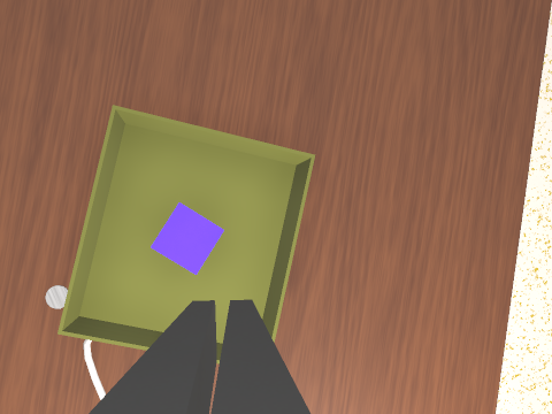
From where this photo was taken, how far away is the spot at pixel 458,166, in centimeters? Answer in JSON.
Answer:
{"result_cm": 51.7}
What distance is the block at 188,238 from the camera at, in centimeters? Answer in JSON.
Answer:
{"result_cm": 43}
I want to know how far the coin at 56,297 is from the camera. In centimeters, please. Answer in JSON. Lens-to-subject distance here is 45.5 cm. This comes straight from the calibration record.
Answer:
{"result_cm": 45.5}
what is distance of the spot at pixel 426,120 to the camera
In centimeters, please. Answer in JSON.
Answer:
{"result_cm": 51.3}
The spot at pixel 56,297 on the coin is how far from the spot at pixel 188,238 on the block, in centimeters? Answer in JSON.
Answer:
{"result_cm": 12.9}
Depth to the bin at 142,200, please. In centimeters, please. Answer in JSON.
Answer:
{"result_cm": 46.7}
